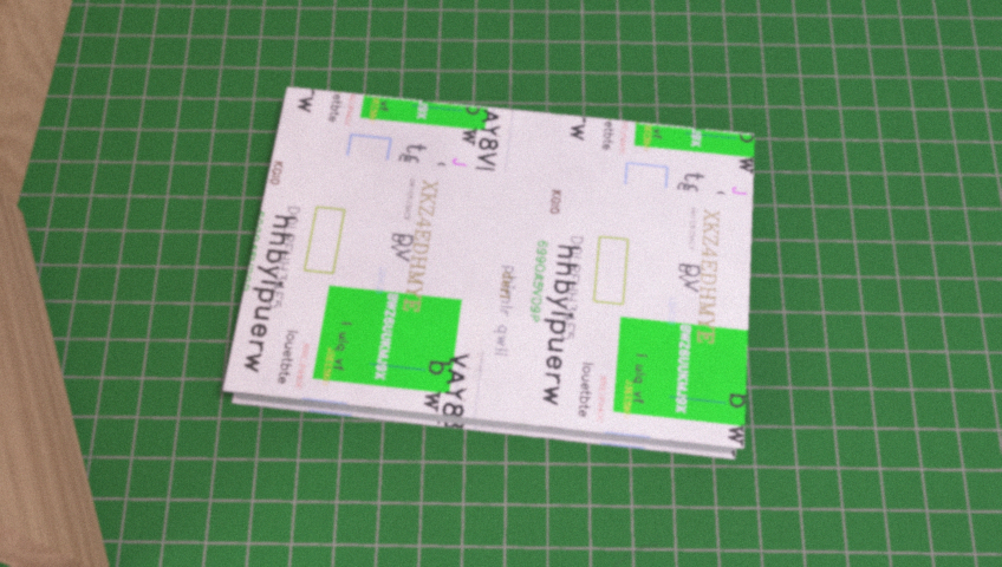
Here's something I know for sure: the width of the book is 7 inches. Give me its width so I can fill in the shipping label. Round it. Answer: 7 inches
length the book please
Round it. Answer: 10 inches
